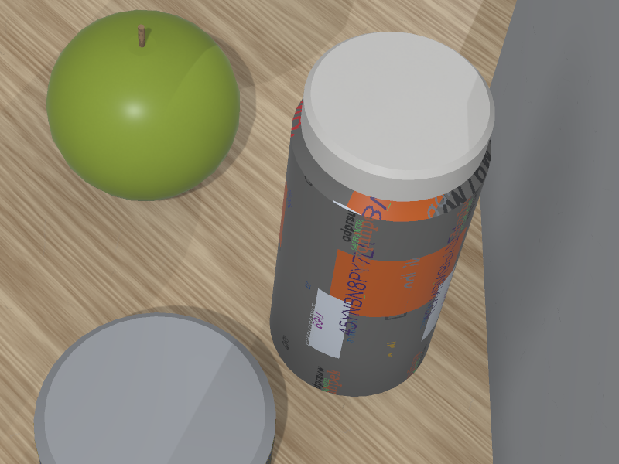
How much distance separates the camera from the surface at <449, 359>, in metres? 0.494
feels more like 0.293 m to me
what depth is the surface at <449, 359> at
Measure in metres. 0.494
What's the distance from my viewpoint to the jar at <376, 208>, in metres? 0.376
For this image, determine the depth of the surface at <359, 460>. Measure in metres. 0.466
